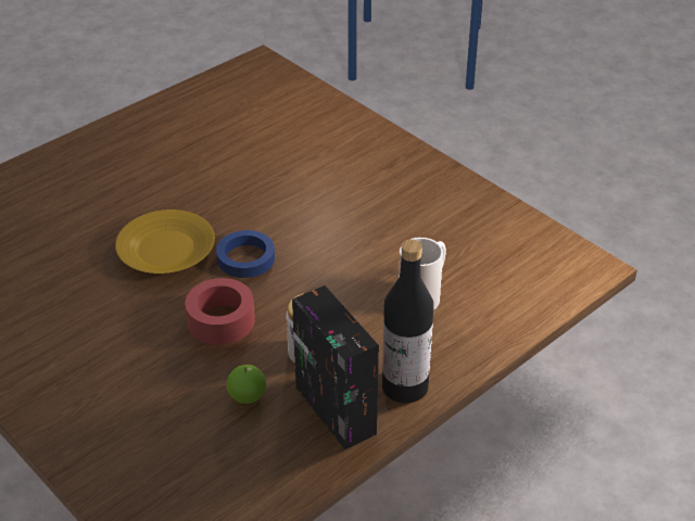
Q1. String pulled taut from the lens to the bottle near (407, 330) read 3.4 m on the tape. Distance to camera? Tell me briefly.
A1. Using the given value, 3.4 m.

